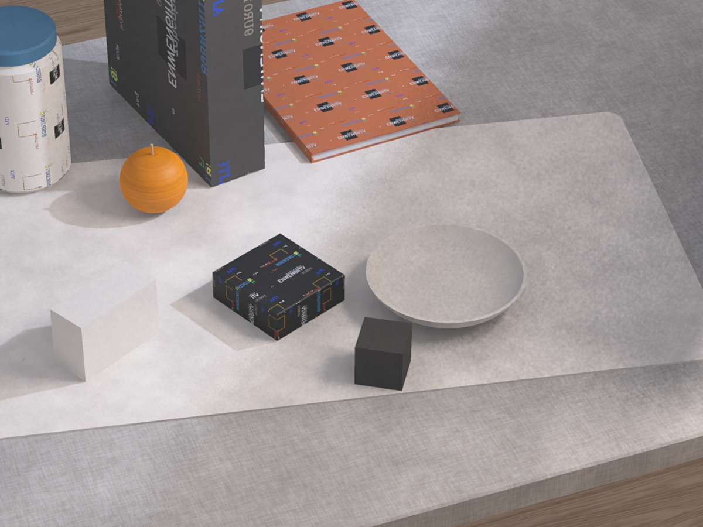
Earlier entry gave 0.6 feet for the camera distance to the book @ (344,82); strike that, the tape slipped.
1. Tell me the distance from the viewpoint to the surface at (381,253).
About 6.4 feet
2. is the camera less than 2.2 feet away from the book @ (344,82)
No
